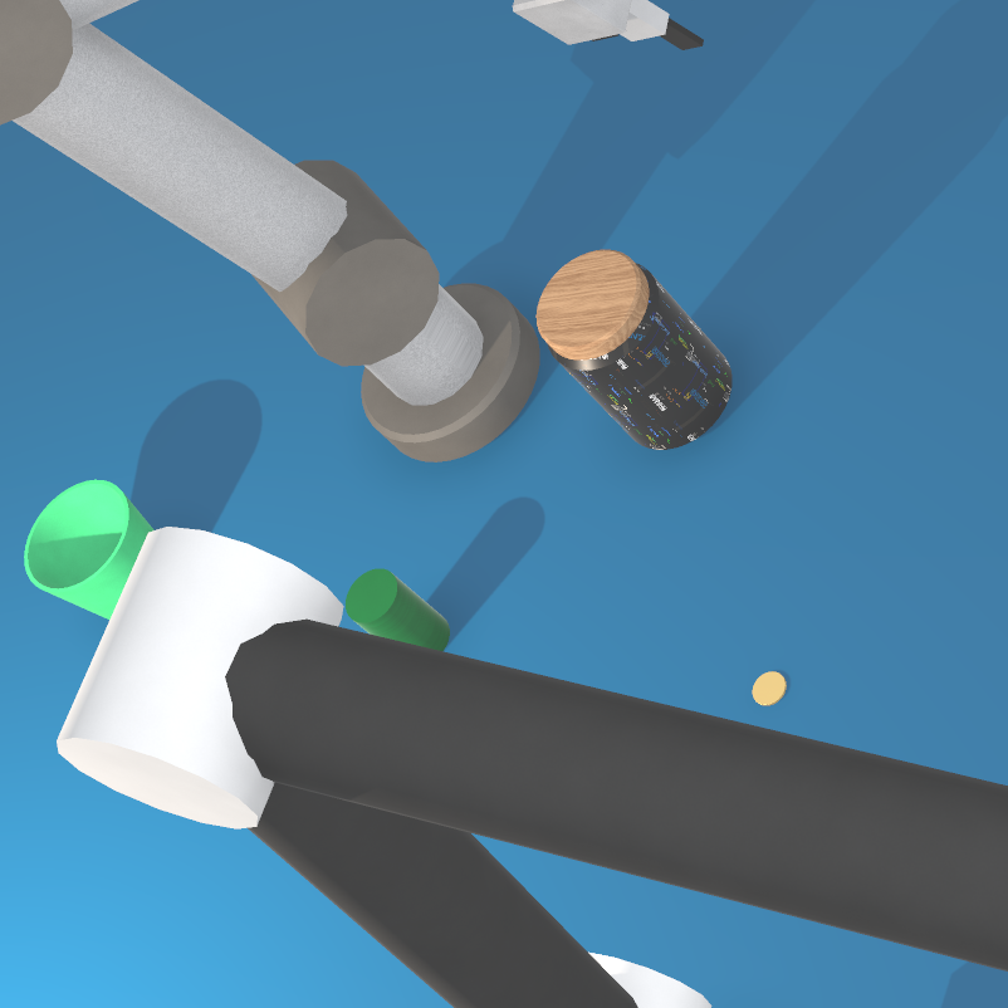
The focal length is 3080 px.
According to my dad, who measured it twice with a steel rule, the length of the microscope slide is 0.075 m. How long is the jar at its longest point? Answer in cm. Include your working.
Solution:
Distance from the camera ≈ 195.1 cm
Endpoints: (558, 270), (710, 426)
Size in the image = √((710 - 558)² + (426 - 270)²) = 218 px
True size = distance from the camera · size in the image / focal length = 195.1 · 218 / 3080 = 13.8 cm
